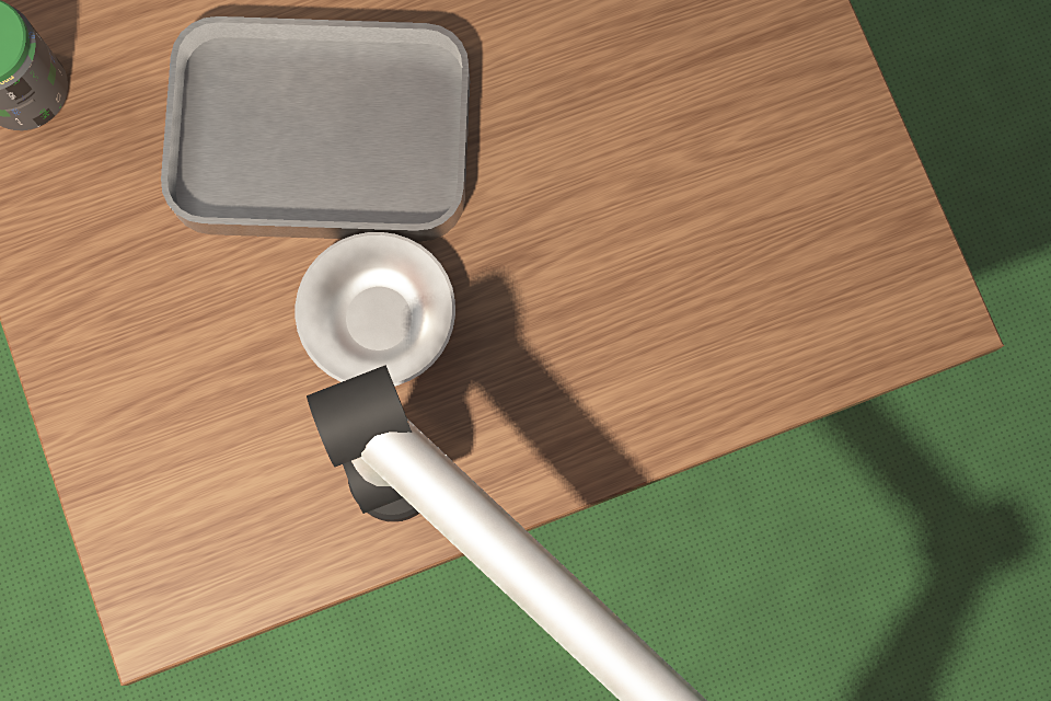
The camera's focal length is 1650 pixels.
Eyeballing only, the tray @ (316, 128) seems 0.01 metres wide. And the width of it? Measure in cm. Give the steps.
Distance from the camera ≈ 157.8 cm
Opposite edges: (166, 124), (467, 133)
Apparent size = √((467 − 166)² + (133 − 124)²) = 301 px
Actual size = distance from the camera × apparent size / focal length = 157.8 × 301 / 1650 = 28.8 cm
